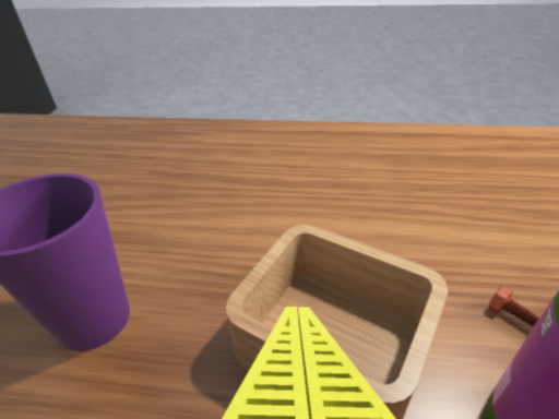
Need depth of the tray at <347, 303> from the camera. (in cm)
About 25.9 cm from the camera.

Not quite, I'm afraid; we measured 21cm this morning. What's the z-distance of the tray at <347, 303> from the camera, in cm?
It's 21 cm, as stated.

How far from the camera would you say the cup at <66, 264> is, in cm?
The depth is 15.5 cm.

